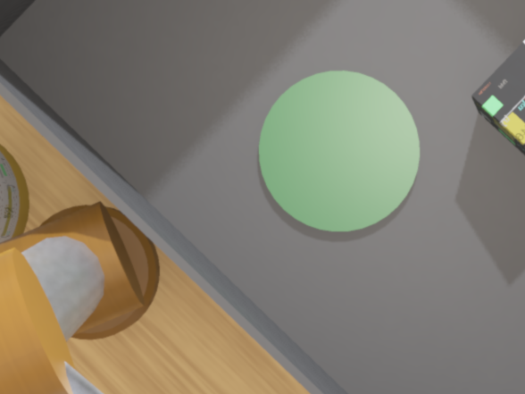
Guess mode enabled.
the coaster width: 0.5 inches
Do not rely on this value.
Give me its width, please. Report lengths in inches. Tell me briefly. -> Around 3.6 inches across.
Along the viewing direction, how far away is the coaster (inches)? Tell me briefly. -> About 46.2 inches.
